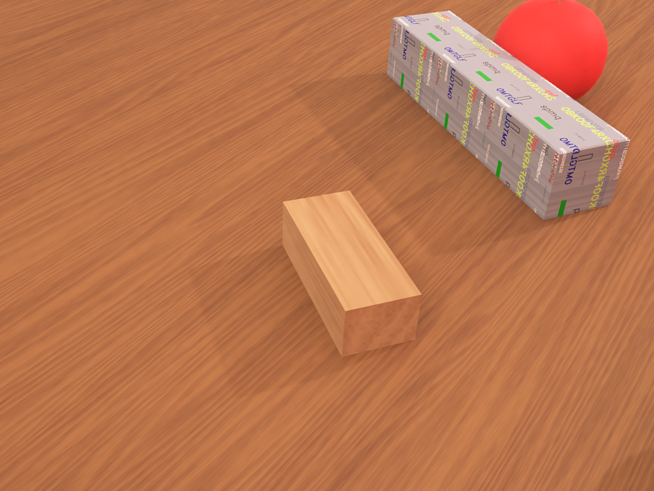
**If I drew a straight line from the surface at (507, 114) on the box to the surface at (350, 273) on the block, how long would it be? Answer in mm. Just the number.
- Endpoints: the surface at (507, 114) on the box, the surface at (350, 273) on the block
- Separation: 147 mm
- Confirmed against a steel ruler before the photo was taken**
147

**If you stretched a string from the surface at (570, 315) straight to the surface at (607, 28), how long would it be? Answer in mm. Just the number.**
354

